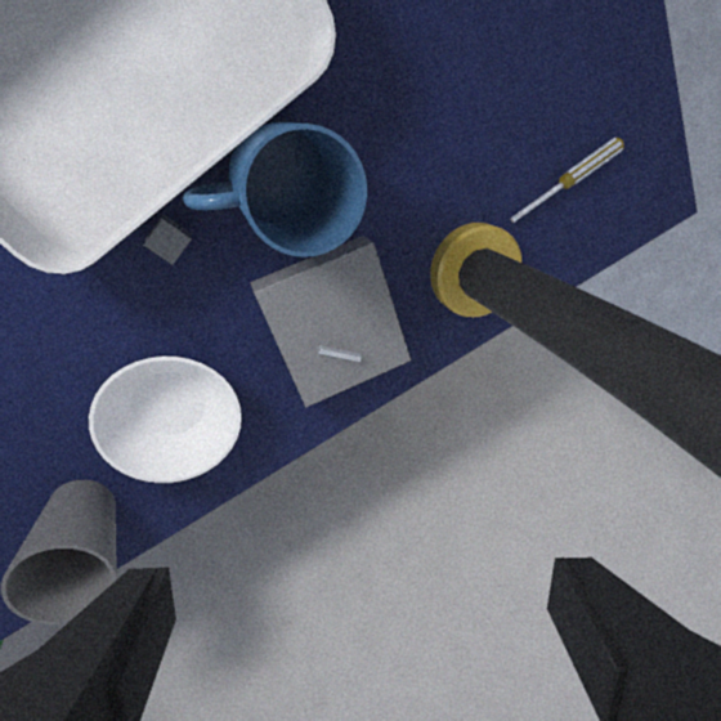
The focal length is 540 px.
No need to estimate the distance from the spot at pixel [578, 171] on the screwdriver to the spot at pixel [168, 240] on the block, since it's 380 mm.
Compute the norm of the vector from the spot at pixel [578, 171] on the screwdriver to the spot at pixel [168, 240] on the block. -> 380 mm
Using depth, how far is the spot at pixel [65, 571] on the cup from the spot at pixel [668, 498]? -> About 636 mm
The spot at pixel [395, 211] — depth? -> About 493 mm
